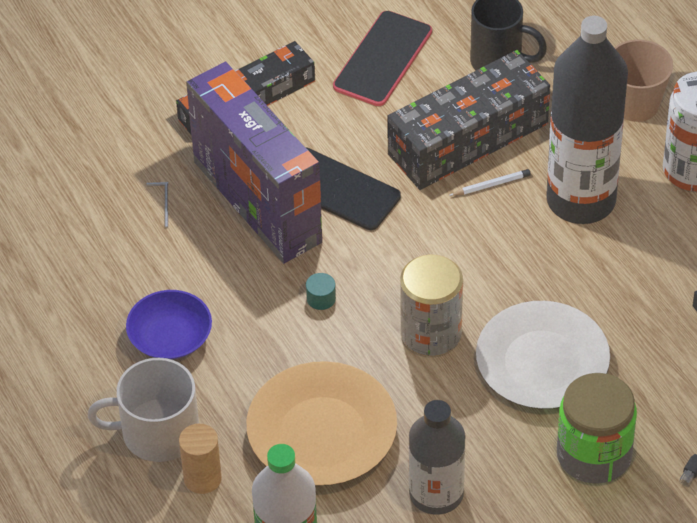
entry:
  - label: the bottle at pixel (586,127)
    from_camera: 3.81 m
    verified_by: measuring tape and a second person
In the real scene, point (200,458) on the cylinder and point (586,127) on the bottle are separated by 0.74 m, point to point.
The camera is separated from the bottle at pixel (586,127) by 3.81 m.
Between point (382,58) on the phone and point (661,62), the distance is 0.44 m.
